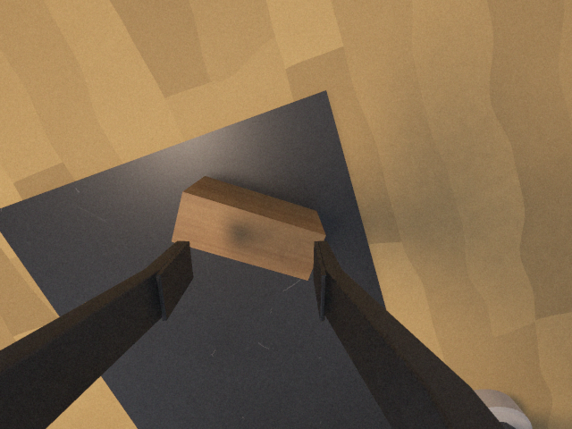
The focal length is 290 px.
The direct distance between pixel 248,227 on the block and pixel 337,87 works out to 12 cm.
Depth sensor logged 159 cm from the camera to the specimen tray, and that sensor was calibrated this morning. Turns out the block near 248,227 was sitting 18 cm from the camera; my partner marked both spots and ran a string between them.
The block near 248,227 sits 18 cm from the camera.
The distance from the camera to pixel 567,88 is 21 cm.
